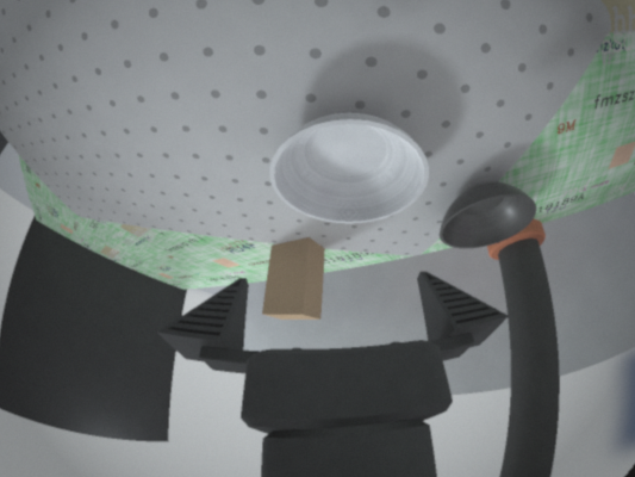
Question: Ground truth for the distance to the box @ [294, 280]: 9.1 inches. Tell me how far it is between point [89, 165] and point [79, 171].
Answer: Around 1.1 inches

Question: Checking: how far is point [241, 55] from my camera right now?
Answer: Around 3.4 inches

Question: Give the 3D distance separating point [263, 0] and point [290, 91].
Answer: Around 1.8 inches

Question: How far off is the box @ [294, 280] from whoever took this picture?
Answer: 9.1 inches

